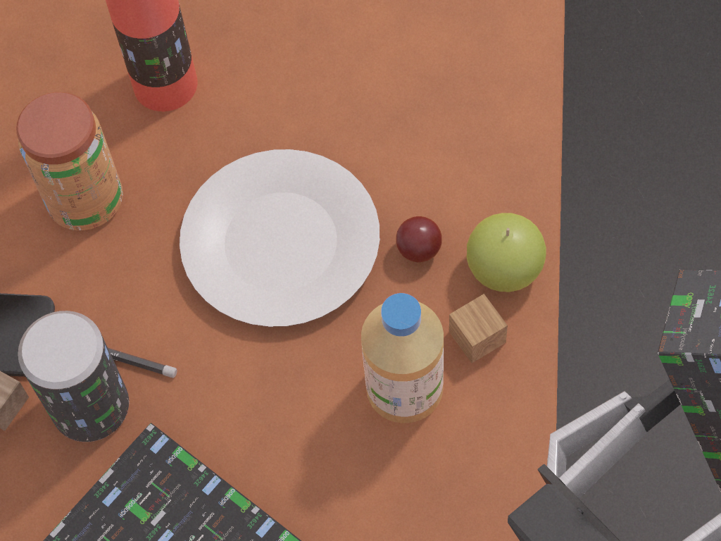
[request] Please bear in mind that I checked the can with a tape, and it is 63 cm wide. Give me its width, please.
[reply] About 63 millimetres, going by the photo. Is 63 cm a typo?
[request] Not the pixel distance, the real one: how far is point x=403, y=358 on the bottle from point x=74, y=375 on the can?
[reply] 251 millimetres.
